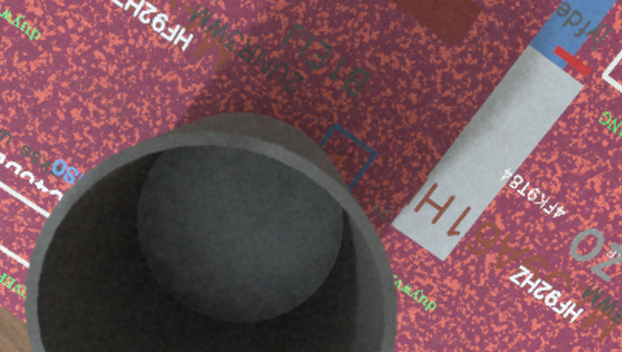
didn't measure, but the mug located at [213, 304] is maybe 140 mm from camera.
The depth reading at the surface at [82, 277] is 173 mm.
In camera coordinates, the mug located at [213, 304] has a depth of 247 mm.
